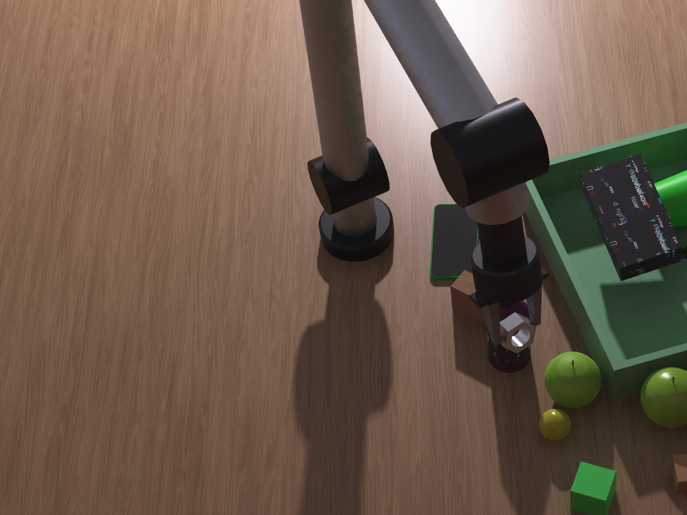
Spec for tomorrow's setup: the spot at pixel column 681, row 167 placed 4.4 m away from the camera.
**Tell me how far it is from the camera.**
2.38 m

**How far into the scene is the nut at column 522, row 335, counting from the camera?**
1.76 m

